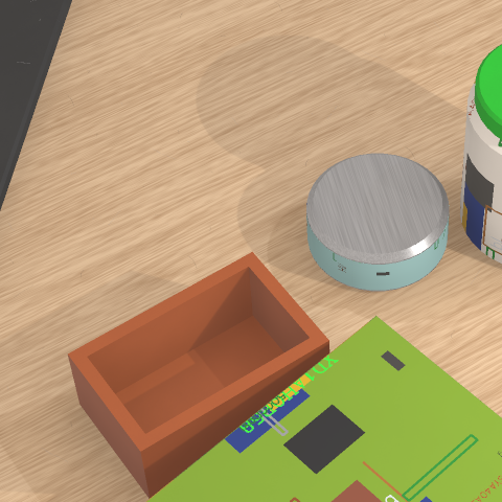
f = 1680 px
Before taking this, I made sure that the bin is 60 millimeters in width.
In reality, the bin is 60 millimeters wide.
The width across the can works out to 61 millimeters.
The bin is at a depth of 709 millimeters.
